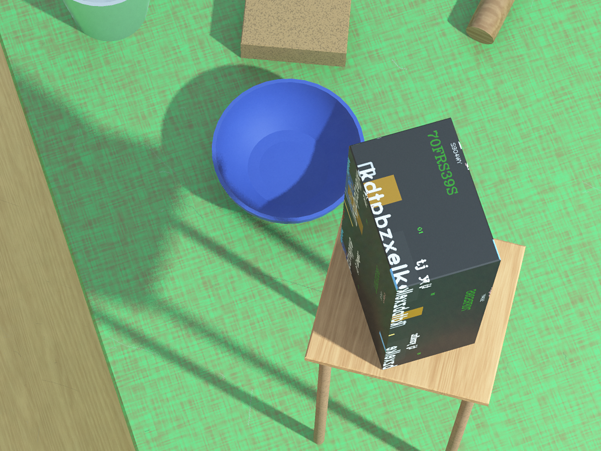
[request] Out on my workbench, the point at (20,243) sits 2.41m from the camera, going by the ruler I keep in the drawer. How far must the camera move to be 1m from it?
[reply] 1.41m
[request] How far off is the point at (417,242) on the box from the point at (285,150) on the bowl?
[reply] 0.5m
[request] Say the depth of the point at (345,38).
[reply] 1.78m
